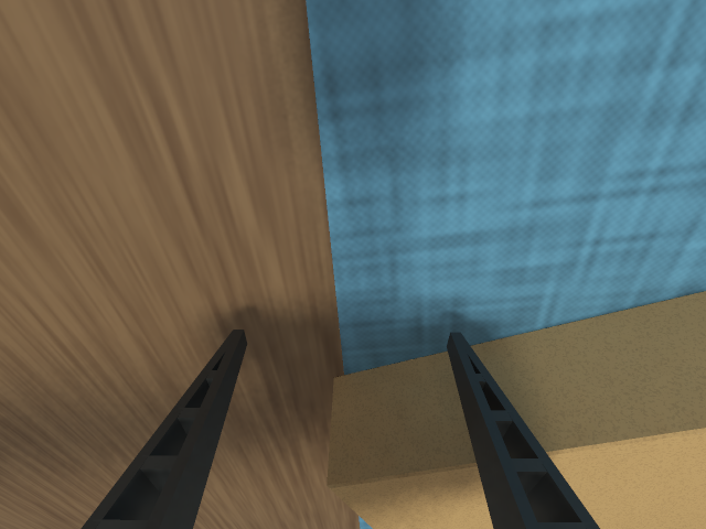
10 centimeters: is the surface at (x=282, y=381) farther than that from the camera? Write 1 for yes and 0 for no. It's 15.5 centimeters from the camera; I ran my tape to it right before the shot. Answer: 1
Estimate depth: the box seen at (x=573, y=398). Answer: roughly 10.8 centimeters
